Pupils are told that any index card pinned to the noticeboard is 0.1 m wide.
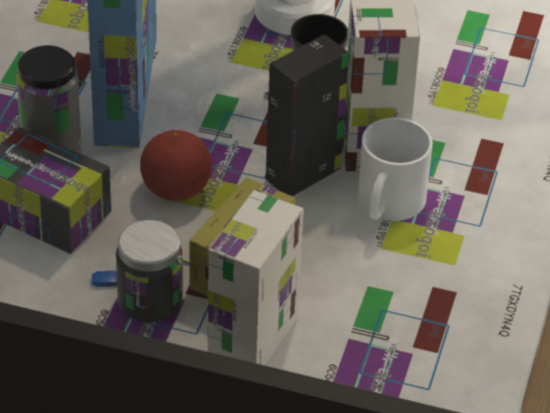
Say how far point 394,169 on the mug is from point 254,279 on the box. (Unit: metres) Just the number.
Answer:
0.3
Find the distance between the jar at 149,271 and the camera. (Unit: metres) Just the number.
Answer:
2.11
